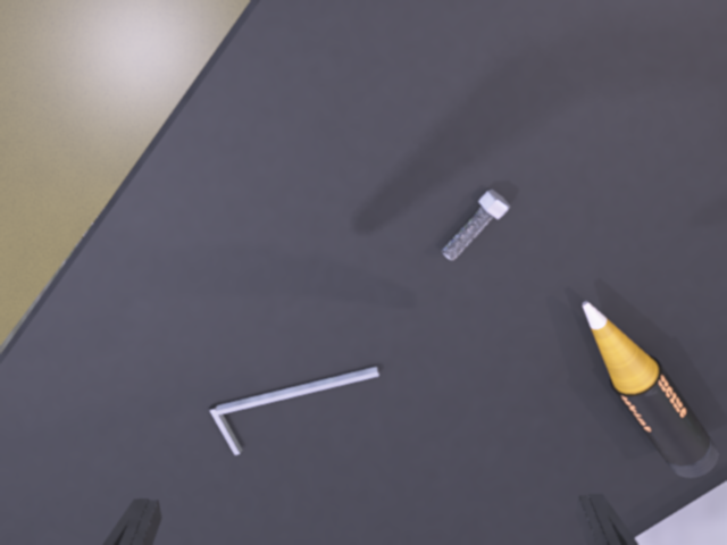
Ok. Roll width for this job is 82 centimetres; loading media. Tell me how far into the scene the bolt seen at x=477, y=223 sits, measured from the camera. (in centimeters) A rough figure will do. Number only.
20

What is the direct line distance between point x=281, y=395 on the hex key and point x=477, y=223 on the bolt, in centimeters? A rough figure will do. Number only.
9

